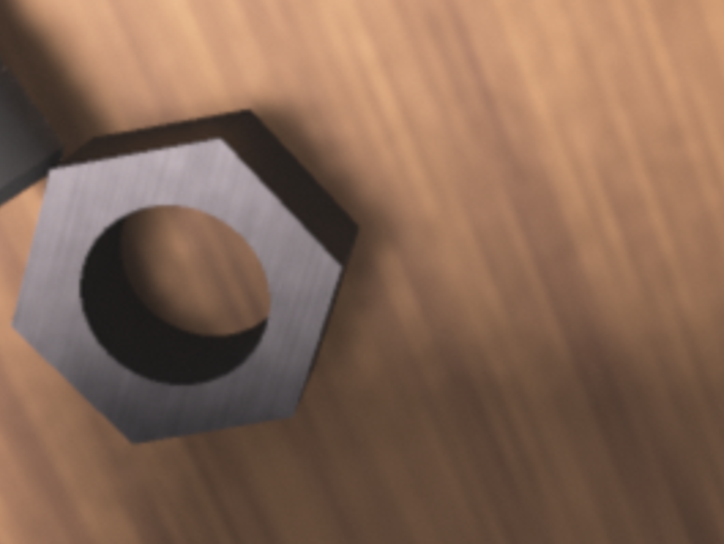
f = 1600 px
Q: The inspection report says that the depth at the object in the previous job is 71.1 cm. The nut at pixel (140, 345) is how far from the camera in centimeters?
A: ~11.3 cm
